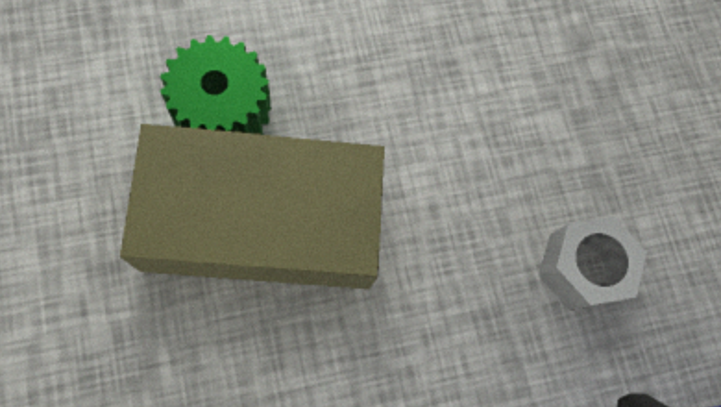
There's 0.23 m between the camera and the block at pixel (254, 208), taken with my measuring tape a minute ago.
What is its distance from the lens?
The stated value is 0.23 m.
